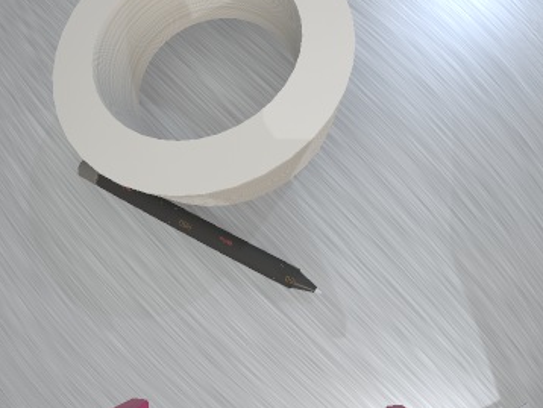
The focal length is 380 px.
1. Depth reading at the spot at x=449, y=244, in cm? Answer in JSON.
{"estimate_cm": 15.8}
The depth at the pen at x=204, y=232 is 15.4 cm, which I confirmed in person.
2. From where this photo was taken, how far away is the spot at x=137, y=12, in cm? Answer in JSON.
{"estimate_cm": 13.9}
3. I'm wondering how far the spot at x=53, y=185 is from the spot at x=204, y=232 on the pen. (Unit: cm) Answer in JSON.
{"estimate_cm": 8.6}
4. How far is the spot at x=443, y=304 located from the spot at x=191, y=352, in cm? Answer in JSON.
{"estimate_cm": 11.8}
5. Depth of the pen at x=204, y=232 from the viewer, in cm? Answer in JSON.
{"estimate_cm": 15.4}
